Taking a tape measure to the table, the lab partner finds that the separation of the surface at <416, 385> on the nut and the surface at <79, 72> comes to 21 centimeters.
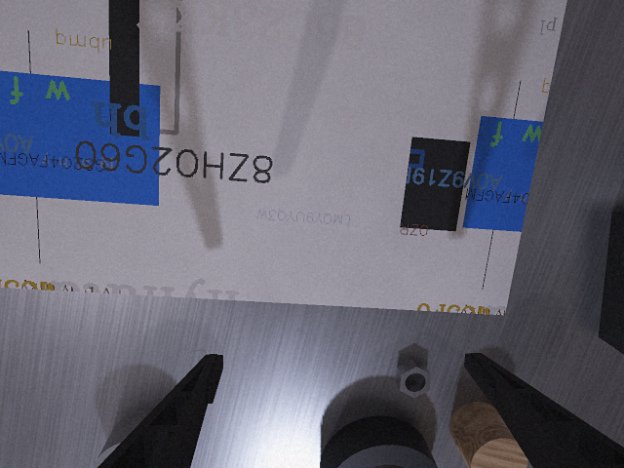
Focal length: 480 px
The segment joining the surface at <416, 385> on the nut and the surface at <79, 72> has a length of 21 centimeters.
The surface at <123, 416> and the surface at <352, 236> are 14.4 centimeters apart.
